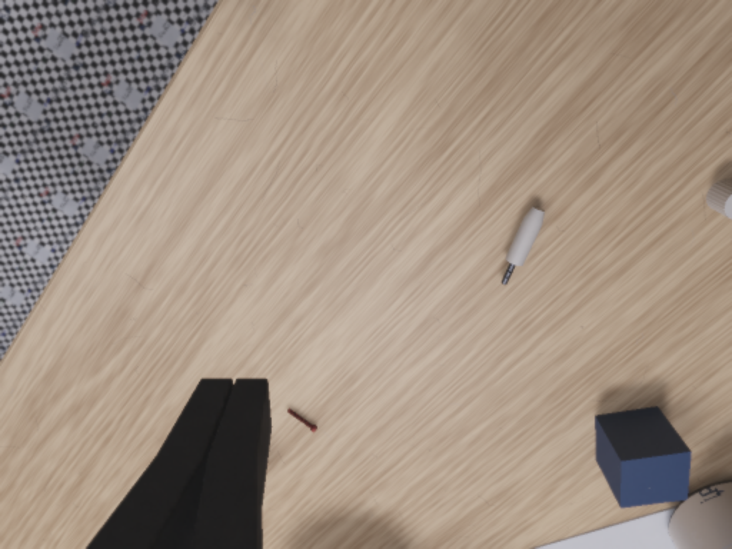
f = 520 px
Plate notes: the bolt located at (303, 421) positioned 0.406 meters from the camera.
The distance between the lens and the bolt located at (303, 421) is 0.406 meters.
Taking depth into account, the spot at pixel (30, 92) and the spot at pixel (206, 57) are 1.387 meters apart.
